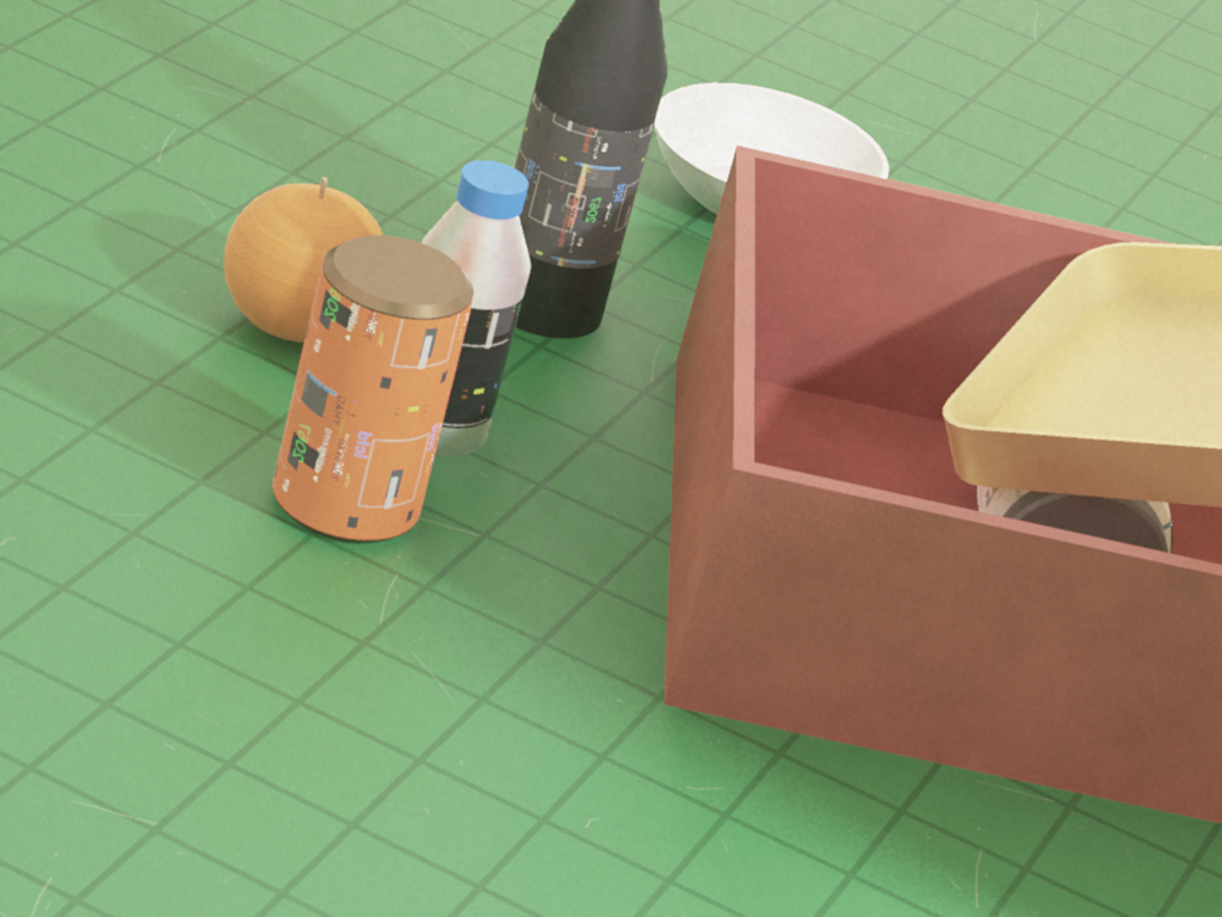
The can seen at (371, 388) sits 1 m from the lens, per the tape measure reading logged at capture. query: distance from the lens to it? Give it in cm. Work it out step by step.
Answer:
Depth ≈ 100.0 cm (given)
So the depth is 100.0 cm.
